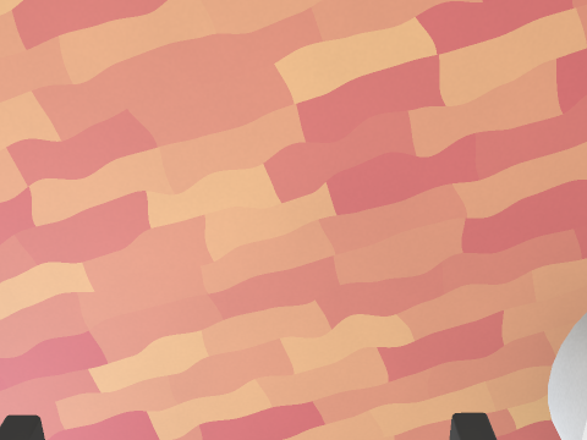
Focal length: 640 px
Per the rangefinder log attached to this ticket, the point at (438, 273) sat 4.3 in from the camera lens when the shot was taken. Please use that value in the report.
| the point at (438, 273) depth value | 4.3 in |
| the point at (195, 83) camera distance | 3.8 in |
